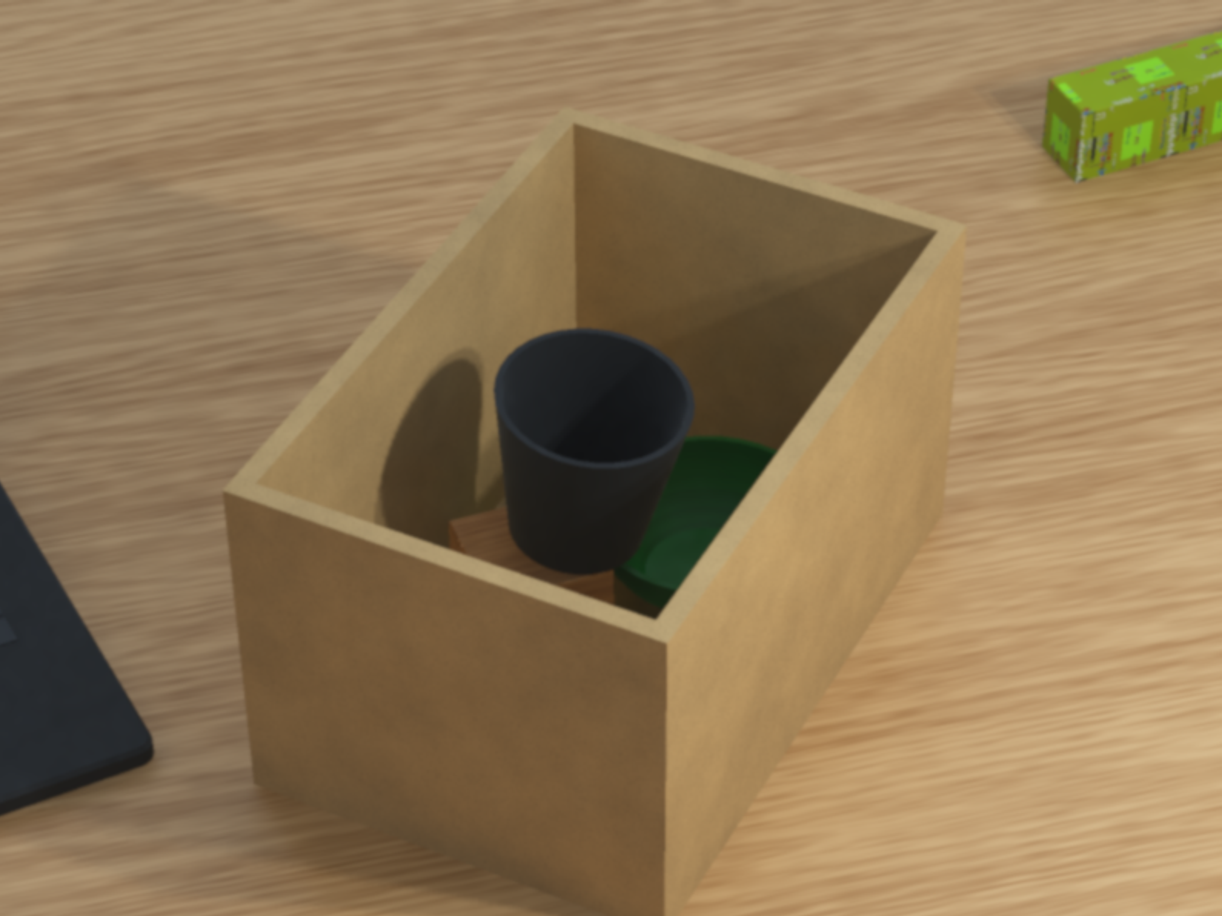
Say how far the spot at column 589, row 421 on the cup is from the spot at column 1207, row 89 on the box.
The distance from the spot at column 589, row 421 on the cup to the spot at column 1207, row 89 on the box is 0.48 metres.
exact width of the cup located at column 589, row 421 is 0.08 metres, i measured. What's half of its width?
That comes to 0.04 metres.
